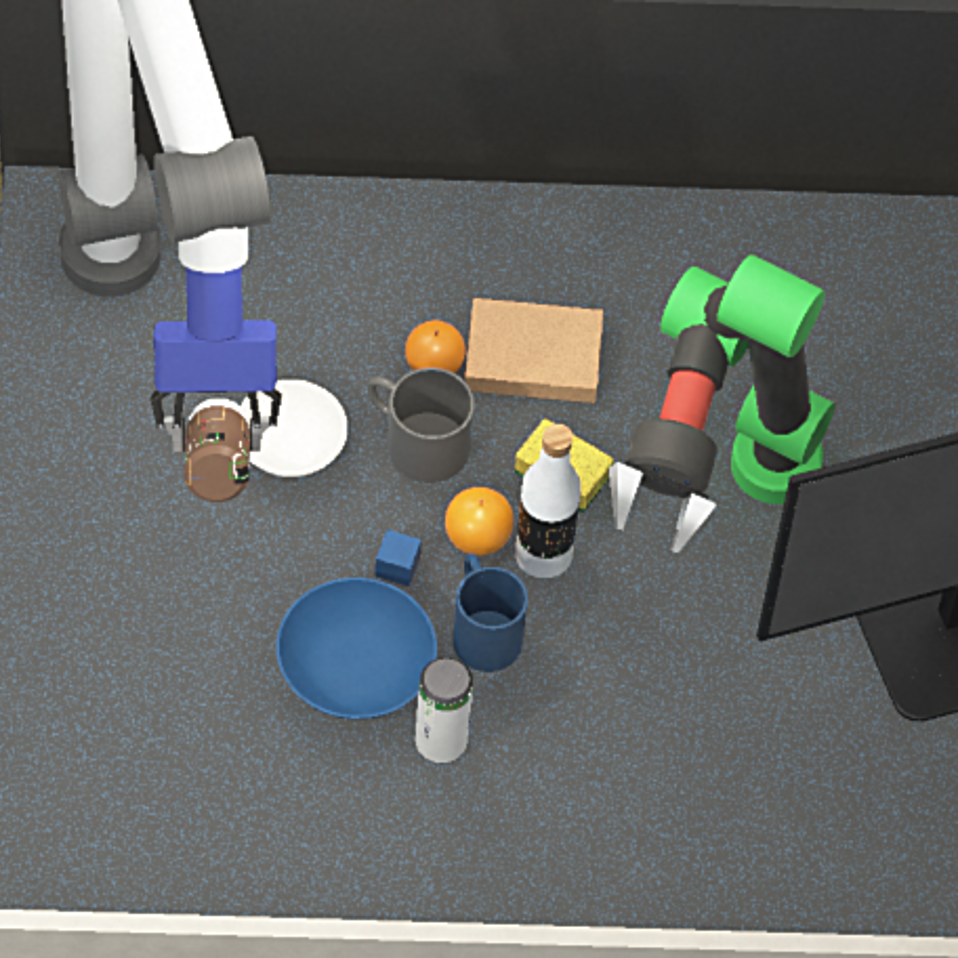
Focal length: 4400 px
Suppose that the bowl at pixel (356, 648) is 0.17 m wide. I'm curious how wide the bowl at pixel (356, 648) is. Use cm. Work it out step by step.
True span = 17.0 cm, as given
No estimate is needed, so the answer is 17.0 cm.
